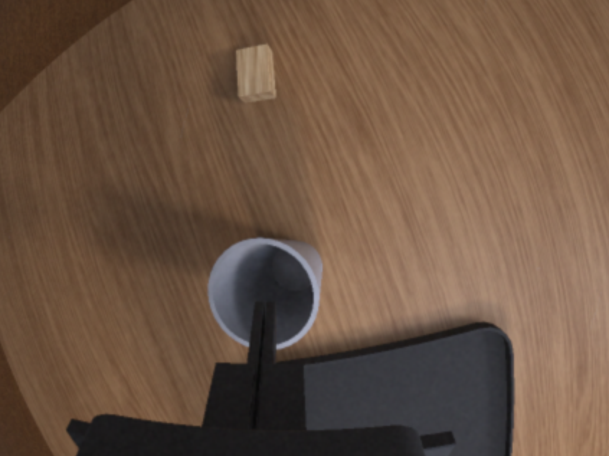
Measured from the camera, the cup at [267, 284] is 0.287m away.
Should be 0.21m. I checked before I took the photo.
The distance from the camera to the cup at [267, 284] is 0.21m.
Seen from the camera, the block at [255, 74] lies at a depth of 0.209m.
